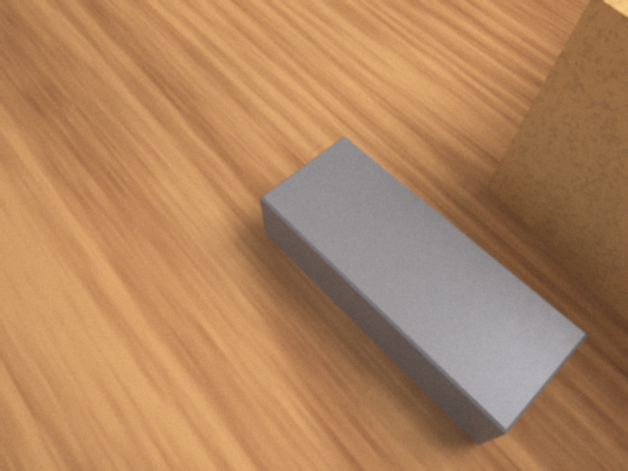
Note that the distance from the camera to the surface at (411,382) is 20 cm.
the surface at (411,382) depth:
20 cm
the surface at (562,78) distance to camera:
18 cm
